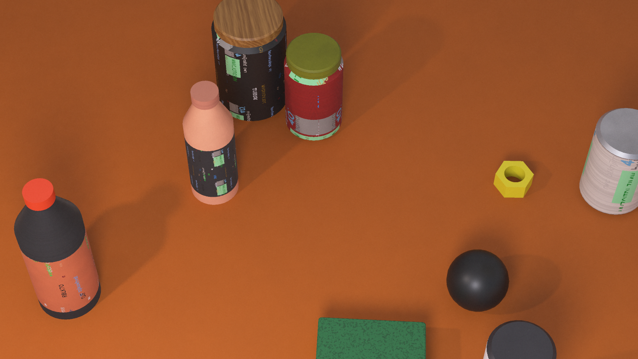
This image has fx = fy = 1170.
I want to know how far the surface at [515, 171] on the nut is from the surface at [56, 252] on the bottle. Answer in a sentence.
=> I get 21.3 inches.
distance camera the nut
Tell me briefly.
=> Around 54.3 inches.
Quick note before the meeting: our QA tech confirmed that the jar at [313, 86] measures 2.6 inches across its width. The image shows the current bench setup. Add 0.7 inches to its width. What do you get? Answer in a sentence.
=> Going by the figure you gave, it's 3.3 inches.
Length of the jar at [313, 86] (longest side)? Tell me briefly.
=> 5.2 inches end to end.
